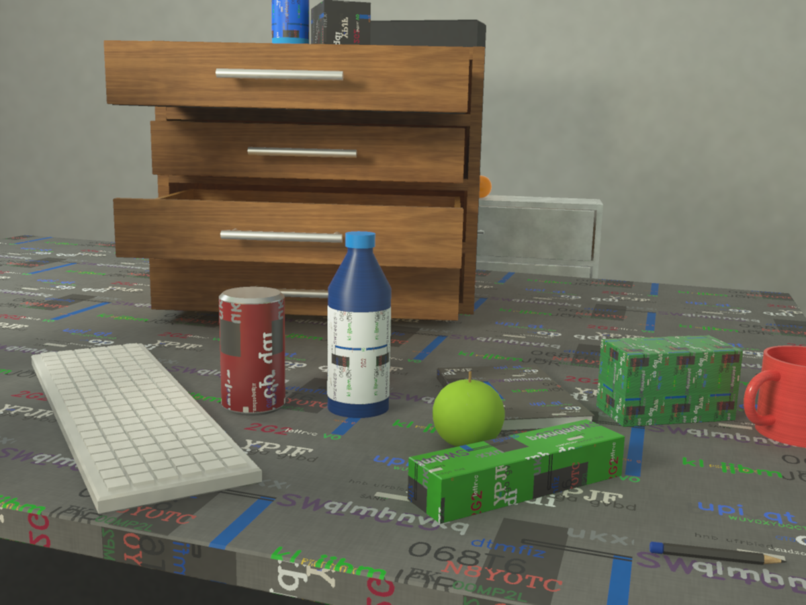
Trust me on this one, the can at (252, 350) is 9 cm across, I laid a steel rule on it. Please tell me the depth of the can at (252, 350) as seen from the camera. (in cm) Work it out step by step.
Actual size ≈ 9.0 cm (as stated)
Edges: (220, 351), (284, 350)
Apparent size = √((284 − 220)² + (351 − 350)²) = 64 px
Focal length ≈ 850 px
Depth = focal length × actual size ÷ apparent size = 850 × 9.0 ÷ 64 = 119.5 cm
